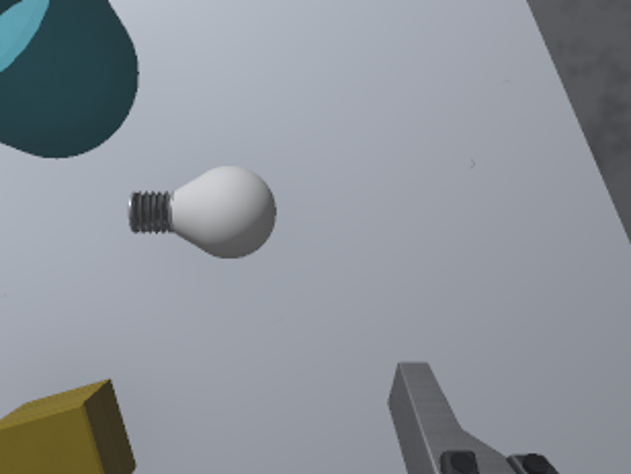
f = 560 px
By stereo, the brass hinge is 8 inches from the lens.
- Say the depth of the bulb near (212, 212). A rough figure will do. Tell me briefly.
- Relative to the camera, the bulb near (212, 212) sits at a depth of 8 inches.
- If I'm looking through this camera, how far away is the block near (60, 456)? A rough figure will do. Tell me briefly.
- The depth of the block near (60, 456) is 8 inches.
